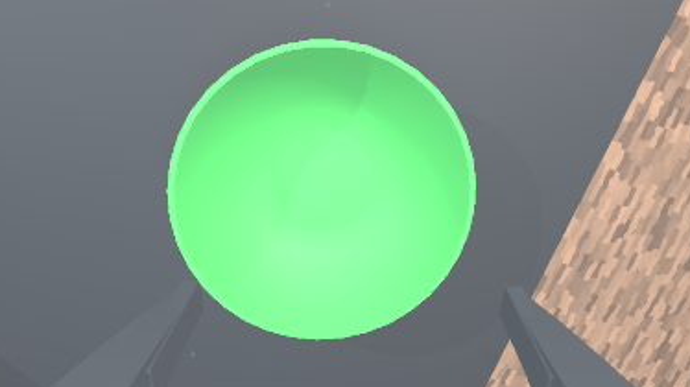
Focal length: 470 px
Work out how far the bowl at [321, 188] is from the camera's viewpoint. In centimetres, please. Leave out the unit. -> 27.7
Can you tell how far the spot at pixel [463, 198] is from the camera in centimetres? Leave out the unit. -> 24.2
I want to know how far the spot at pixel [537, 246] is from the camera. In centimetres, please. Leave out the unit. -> 30.4
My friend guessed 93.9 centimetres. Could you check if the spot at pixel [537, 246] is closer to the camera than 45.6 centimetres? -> Yes.
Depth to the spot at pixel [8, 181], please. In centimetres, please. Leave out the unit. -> 26.3
